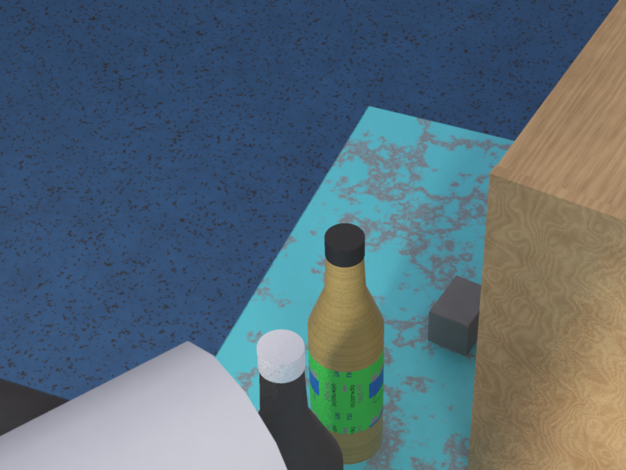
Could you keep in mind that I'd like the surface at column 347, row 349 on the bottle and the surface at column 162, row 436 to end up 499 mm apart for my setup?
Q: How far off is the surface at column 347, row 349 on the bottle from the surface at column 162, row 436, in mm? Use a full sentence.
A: Measured in 3D, the distance from the surface at column 347, row 349 on the bottle to the surface at column 162, row 436 is 580 mm.
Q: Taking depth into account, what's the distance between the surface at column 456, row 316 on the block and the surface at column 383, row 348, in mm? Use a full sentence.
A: The segment joining the surface at column 456, row 316 on the block and the surface at column 383, row 348 has a length of 147 mm.
